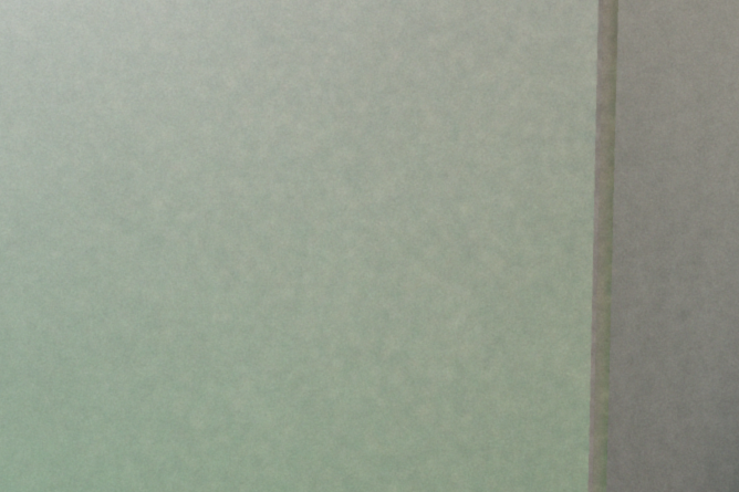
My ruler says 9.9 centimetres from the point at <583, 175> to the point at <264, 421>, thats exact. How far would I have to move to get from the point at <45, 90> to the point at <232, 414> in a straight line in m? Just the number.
0.086
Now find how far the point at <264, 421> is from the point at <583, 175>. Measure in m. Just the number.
0.099
